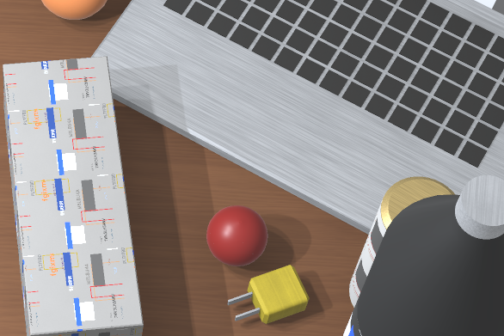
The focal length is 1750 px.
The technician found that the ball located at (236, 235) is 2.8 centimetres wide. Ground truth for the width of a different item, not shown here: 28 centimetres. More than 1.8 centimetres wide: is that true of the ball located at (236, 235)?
Yes
